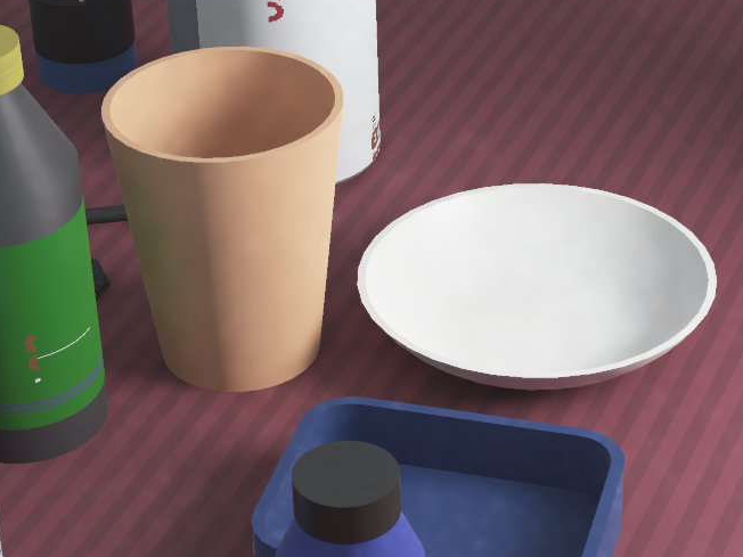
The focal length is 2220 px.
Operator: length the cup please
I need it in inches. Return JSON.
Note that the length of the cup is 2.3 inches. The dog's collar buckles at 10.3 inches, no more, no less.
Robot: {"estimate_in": 2.3}
